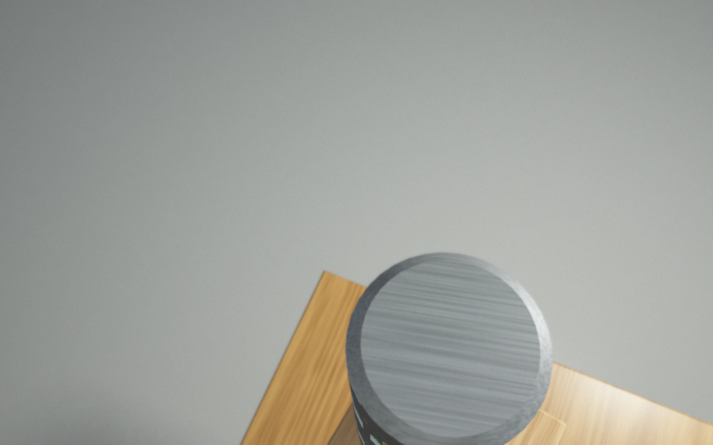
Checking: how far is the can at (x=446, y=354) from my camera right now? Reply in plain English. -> Relative to the camera, the can at (x=446, y=354) sits at a depth of 156 mm.
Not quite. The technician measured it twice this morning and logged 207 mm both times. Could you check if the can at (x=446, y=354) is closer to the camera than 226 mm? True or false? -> true
